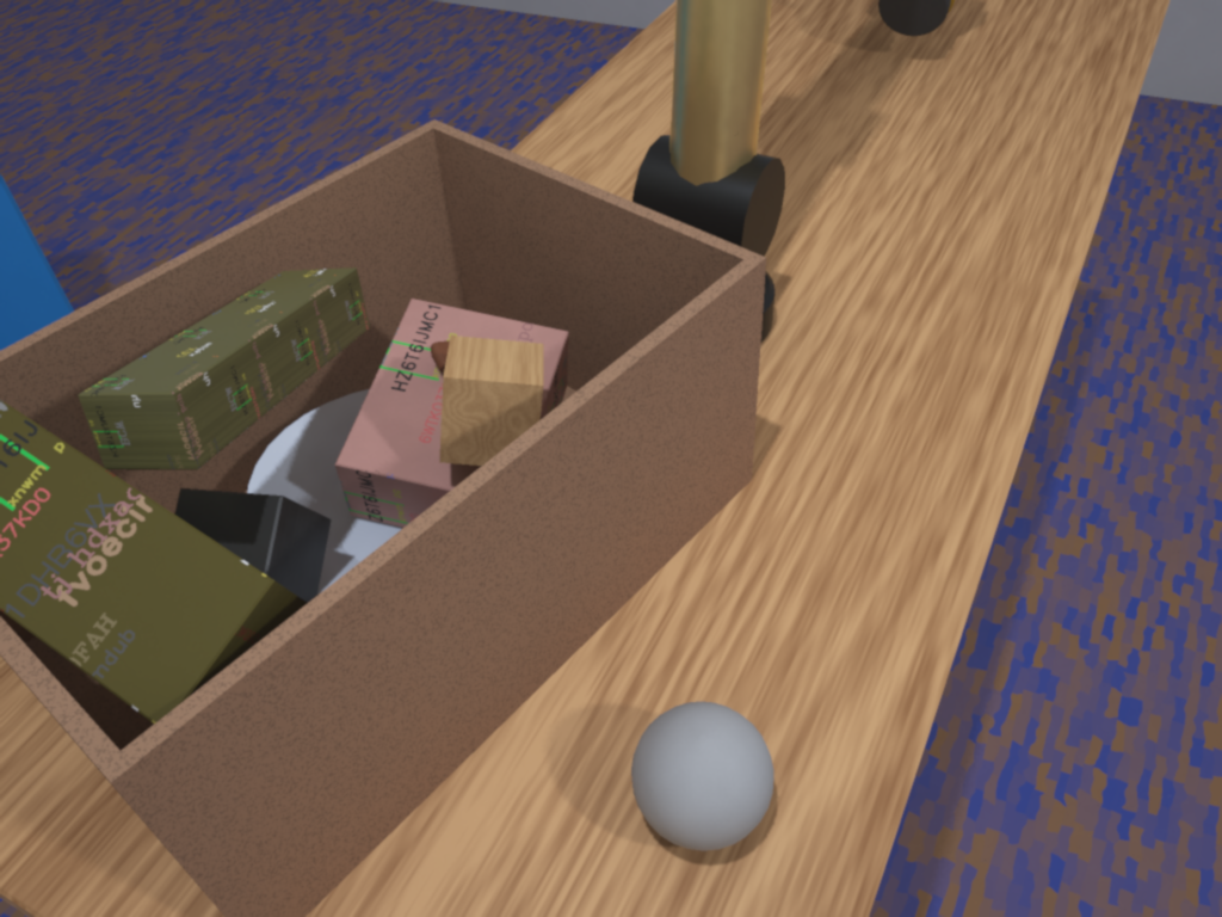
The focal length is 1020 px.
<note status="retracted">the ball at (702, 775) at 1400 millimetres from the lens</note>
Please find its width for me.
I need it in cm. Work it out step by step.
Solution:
Distance ≈ 46.3 cm
Edges: (650, 723), (754, 827)
Size in the image = √((754 − 650)² + (827 − 723)²) = 147 px
Physical size = distance × size in the image / focal length = 46.3 × 147 / 1020 = 6.7 cm
